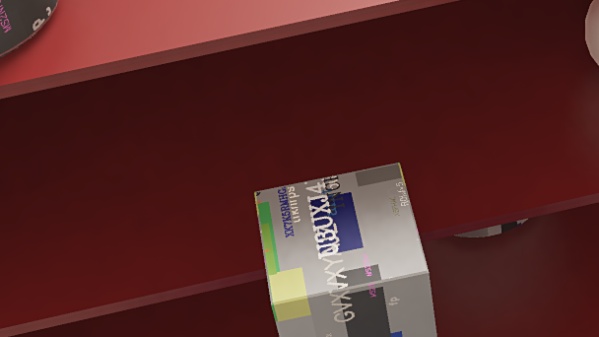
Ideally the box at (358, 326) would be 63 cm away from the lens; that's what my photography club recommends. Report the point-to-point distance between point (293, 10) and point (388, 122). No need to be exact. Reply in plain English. It comes to 17 cm.
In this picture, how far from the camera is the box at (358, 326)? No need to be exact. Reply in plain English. Somewhere near 59 cm.
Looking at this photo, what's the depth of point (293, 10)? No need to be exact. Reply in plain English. Point (293, 10) sits about 57 cm away.
